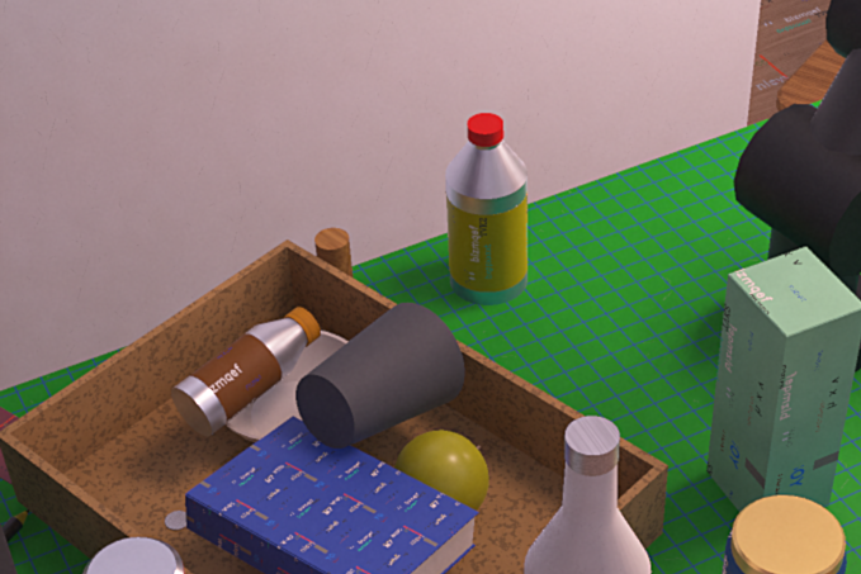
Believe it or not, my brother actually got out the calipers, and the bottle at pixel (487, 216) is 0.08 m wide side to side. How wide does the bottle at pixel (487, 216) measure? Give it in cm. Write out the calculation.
Physical span ≈ 8.0 cm (your figure)
So the width is 8.0 cm.
